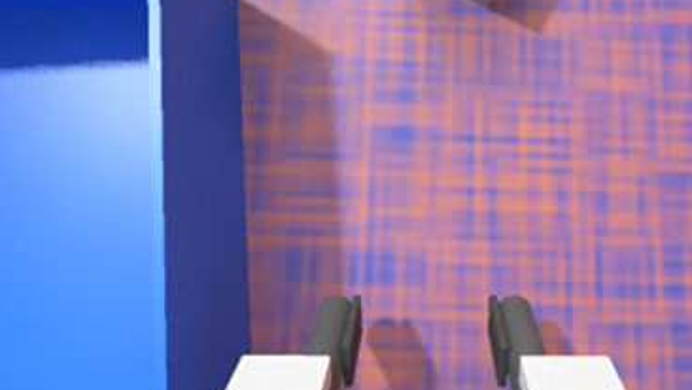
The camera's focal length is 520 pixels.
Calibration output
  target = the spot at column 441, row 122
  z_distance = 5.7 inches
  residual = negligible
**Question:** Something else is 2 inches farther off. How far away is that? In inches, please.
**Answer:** 7.7

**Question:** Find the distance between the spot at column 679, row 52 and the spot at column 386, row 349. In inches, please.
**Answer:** 4.8

